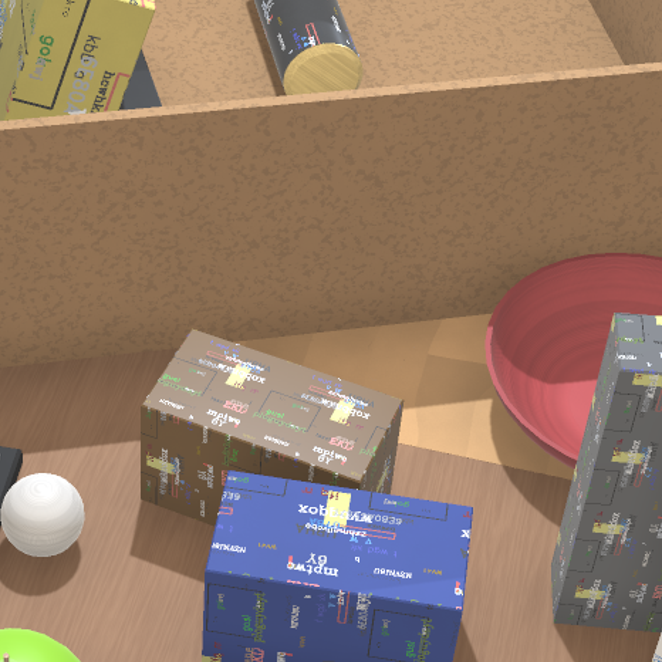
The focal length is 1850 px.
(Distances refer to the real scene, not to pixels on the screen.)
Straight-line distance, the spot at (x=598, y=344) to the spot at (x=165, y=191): 28 centimeters.
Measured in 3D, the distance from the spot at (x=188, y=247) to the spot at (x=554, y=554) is 26 centimeters.
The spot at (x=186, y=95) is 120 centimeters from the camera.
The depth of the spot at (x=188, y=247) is 99 centimeters.
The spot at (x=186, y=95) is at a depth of 120 centimeters.
